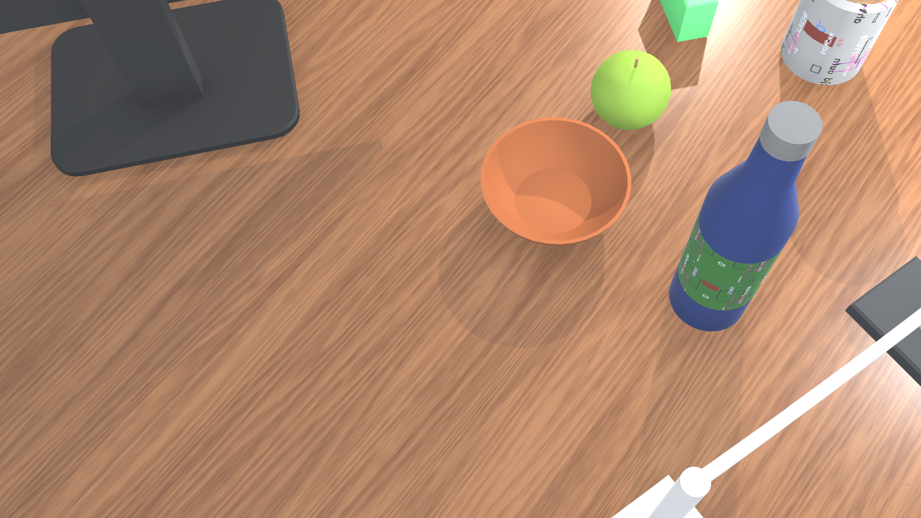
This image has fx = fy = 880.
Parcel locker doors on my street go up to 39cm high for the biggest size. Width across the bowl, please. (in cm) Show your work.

Distance ~ 71.7 cm
Endpoints: (481, 181), (631, 181)
Size in pixels = 631 - 481 = 150 px
Actual size = distance * size in pixels / focal length = 71.7 * 150 / 880 = 12.2 cm
